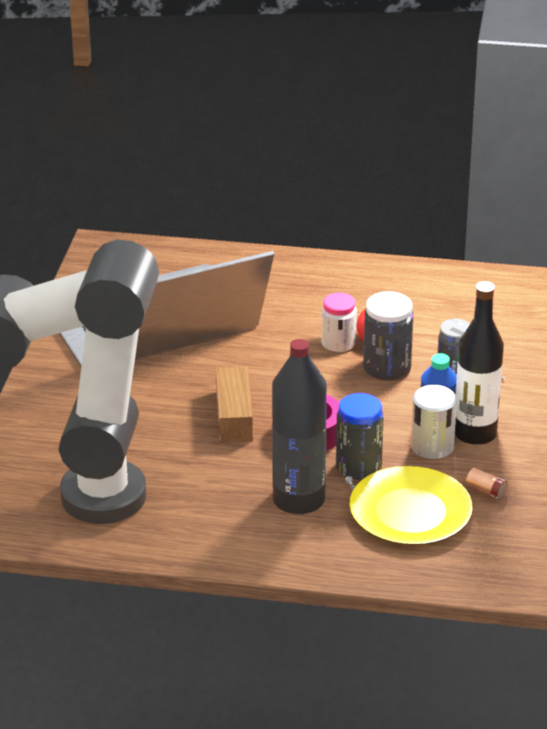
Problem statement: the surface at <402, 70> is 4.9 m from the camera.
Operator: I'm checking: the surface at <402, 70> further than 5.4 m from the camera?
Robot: No.
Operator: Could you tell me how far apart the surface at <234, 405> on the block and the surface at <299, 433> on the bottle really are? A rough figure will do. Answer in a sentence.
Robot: I get 0.2 m.
